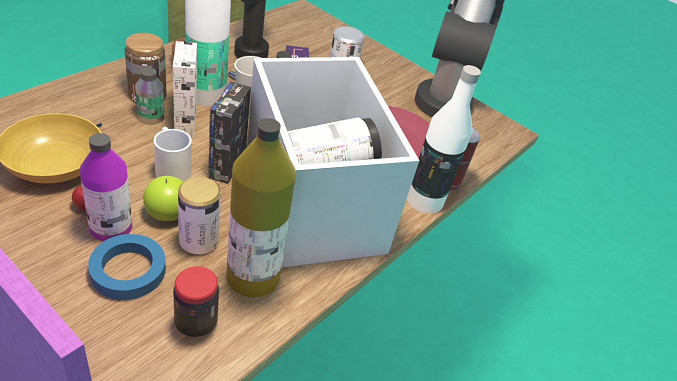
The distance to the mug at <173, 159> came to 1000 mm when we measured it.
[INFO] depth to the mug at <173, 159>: 1000 mm.
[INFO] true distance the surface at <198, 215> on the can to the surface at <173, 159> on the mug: 168 mm.
